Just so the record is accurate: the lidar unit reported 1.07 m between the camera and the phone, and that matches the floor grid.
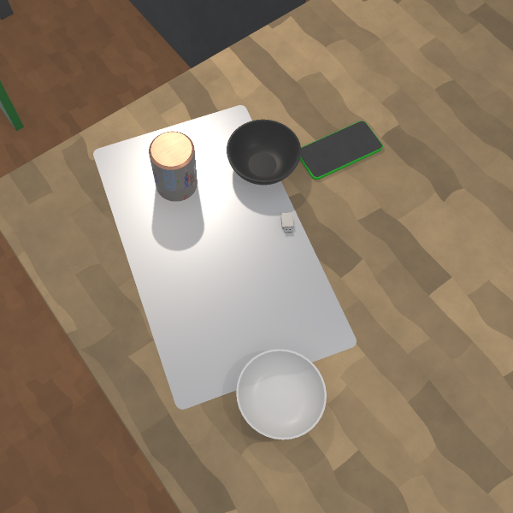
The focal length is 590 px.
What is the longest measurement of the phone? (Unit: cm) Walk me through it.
Depth = 107.0 cm (your figure)
Opposite edges: (304, 165), (374, 133)
Apparent span = sqrt((374 - 304)**2 + (165 - 133)**2) = 77 px
True span = depth * apparent span / focal length = 107.0 * 77 / 590 = 14.0 cm
